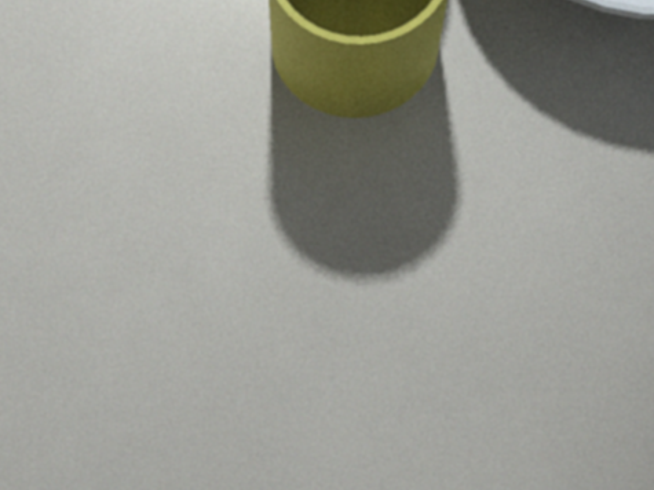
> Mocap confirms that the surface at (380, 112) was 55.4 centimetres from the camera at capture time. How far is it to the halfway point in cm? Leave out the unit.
27.7
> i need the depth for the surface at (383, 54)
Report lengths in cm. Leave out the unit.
50.8
